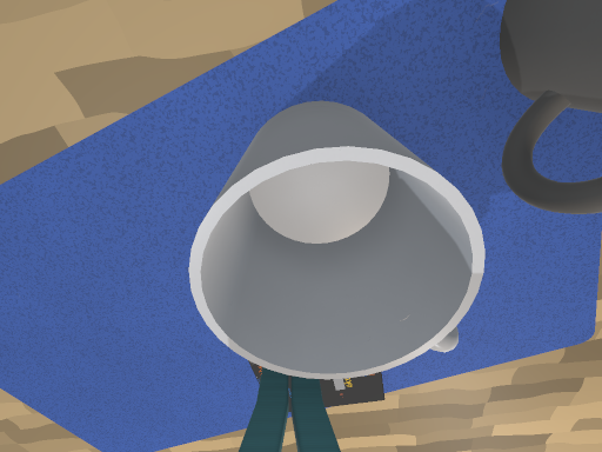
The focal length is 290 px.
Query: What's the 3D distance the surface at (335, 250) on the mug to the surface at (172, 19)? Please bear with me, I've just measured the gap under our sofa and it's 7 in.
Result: 5 in
